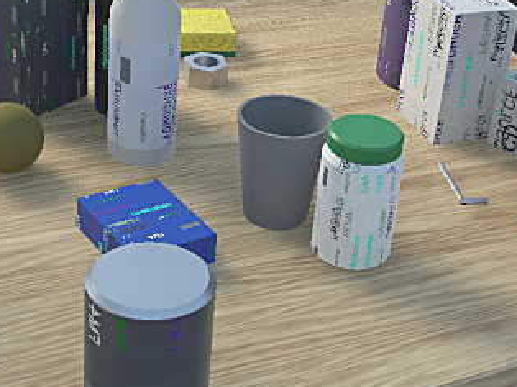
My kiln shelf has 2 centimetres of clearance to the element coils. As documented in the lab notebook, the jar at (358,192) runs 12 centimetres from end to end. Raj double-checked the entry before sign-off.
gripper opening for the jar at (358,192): 6 centimetres
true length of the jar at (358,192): 12 centimetres
